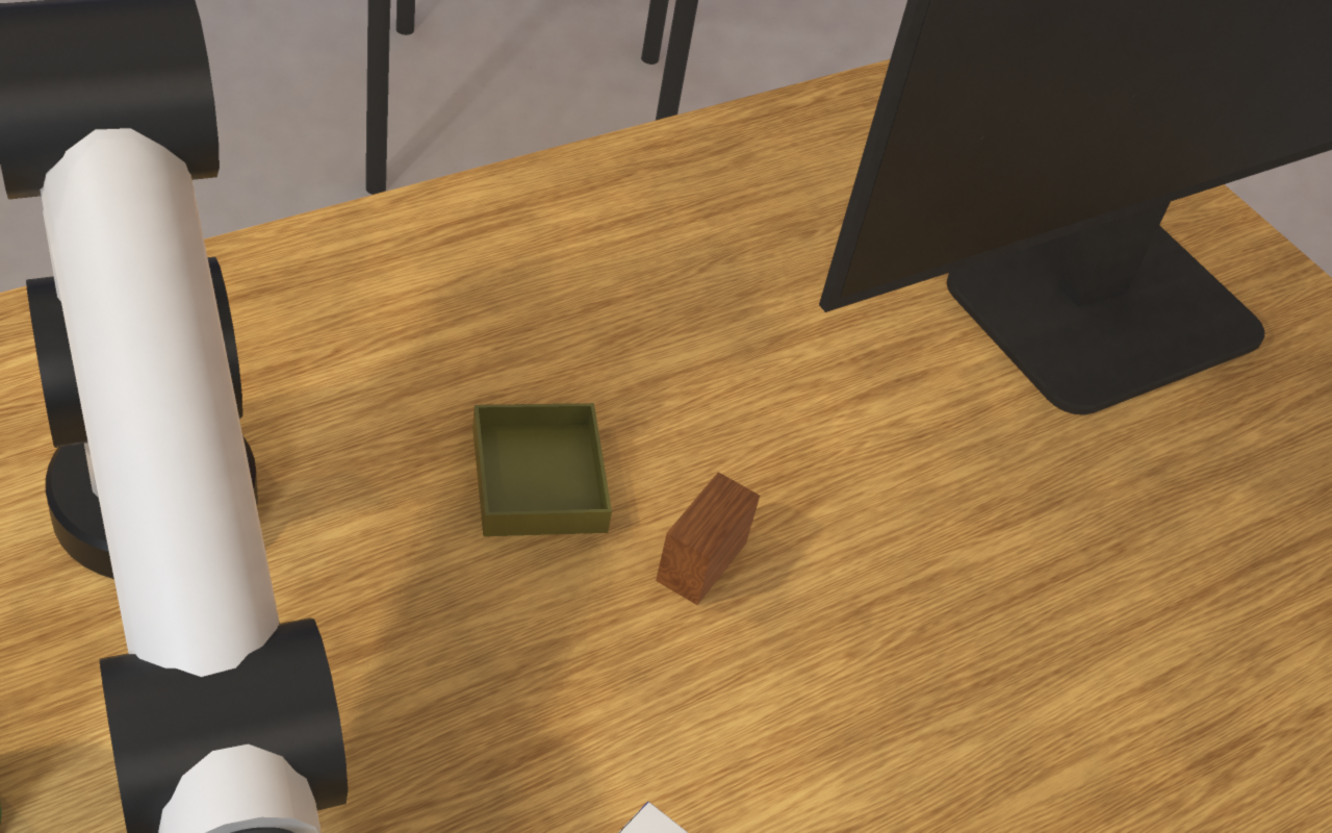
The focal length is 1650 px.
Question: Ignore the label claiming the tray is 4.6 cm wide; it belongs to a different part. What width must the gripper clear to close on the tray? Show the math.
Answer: Distance from the camera ≈ 111.1 cm
Opposite edges: (476, 471), (603, 466)
Apparent size = √((603 - 476)² + (471 - 466)²) = 127 px
Actual size = distance from the camera · apparent size / focal length = 111.1 · 127 / 1650 = 8.6 cm
